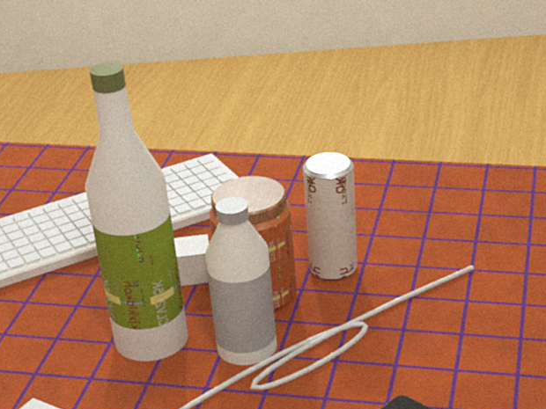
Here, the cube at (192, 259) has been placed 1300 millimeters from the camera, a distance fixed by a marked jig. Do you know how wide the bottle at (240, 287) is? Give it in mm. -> Approx. 61 millimeters.
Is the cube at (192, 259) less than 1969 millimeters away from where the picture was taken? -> Yes.
